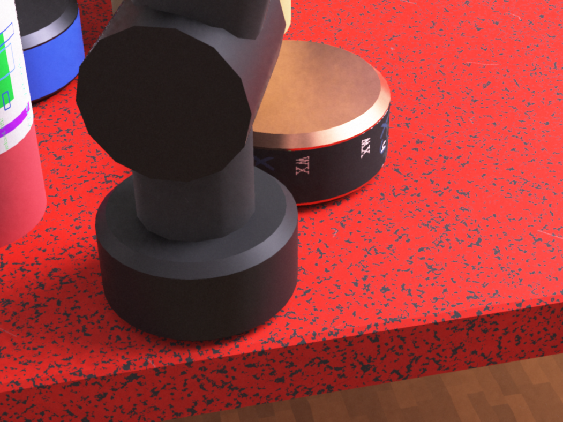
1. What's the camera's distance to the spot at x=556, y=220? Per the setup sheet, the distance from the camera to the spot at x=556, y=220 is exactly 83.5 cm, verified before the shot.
83.5 cm.
